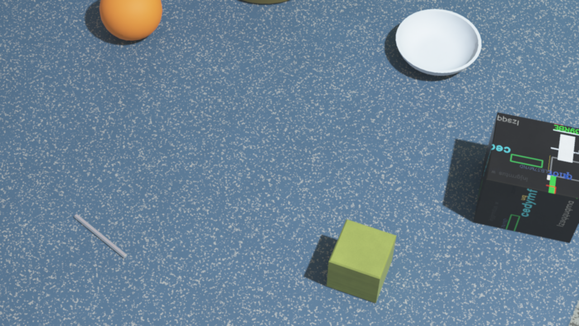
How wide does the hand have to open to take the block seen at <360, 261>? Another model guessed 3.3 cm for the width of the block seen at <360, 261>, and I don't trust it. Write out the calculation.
Depth ≈ 86.2 cm
Edges: (333, 251), (388, 270)
Apparent span = √((388 - 333)² + (270 - 251)²) = 58 px
Focal length ≈ 1000 px
Actual span = depth · apparent span / focal length = 86.2 · 58 / 1000 = 5.0 cm
